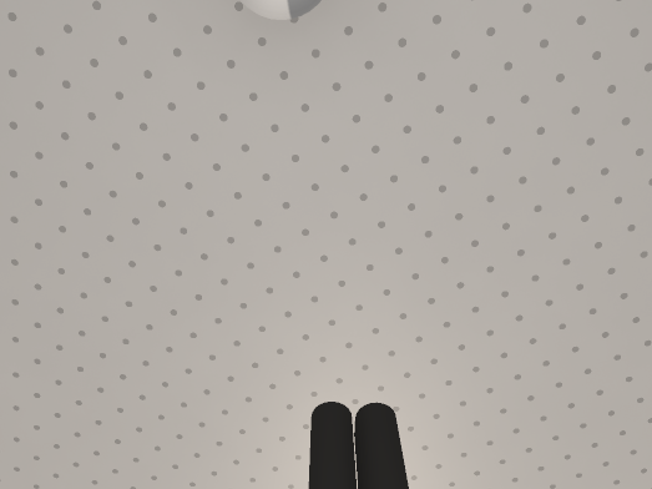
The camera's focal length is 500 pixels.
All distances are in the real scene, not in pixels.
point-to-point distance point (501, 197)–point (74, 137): 18 cm.
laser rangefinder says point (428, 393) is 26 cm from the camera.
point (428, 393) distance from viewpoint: 26 cm.
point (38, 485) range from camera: 29 cm.
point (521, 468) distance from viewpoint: 28 cm.
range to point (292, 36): 19 cm.
